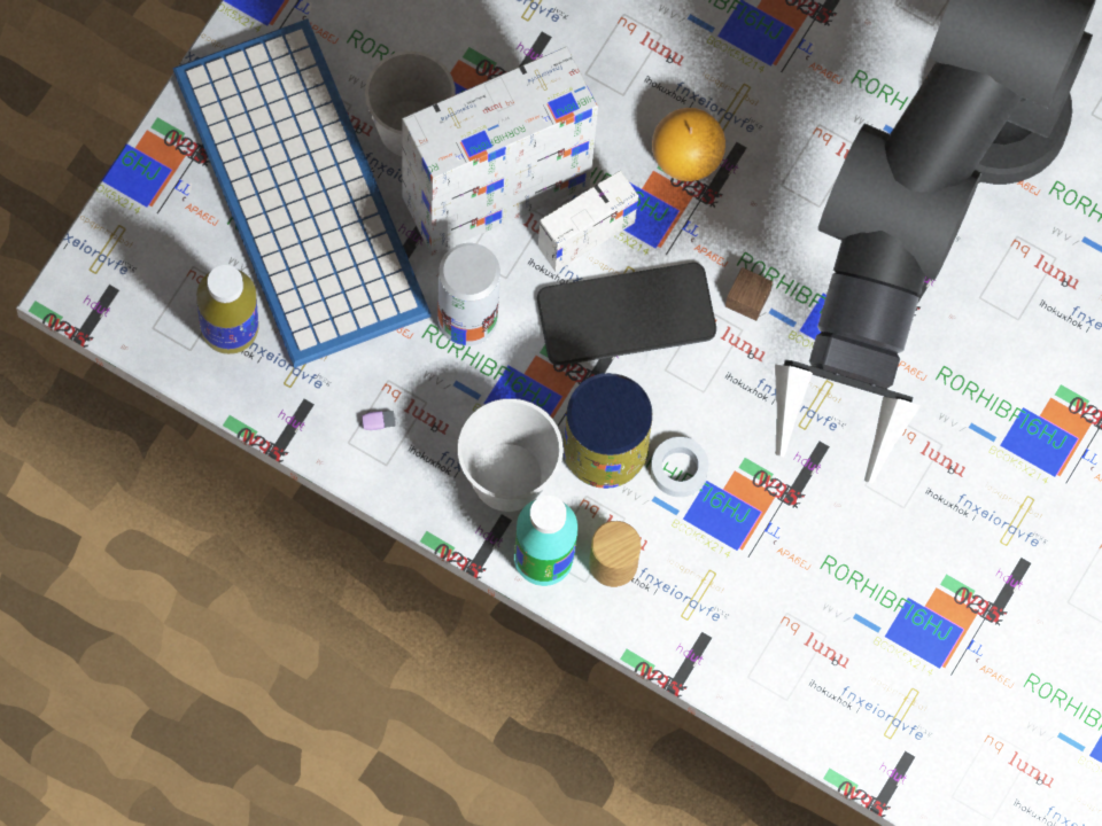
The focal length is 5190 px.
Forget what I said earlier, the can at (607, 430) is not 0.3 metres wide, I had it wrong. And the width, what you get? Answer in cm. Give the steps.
Distance from the camera ≈ 445.4 cm
Edge pixels: (565, 425), (649, 436)
Apparent span = sqrt((649 - 565)^2 + (436 - 425)^2) = 85 px
Actual span = distance from the camera * apparent span / focal length = 445.4 * 85 / 5190 = 7.3 cm
